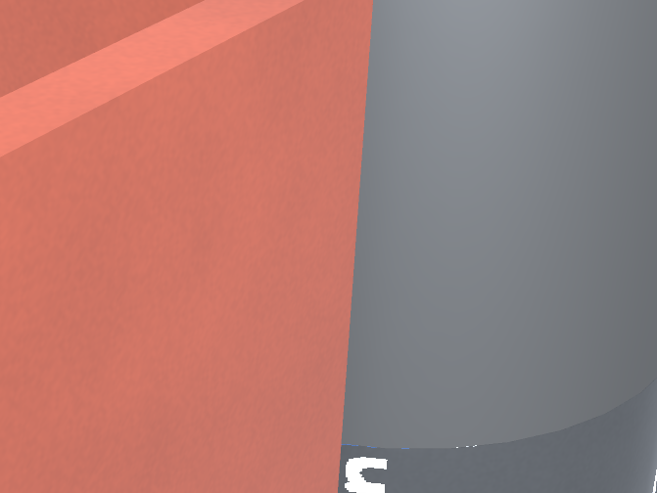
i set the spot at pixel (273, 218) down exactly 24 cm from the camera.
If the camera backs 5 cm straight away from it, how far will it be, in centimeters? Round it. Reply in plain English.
It works out to 29 cm.
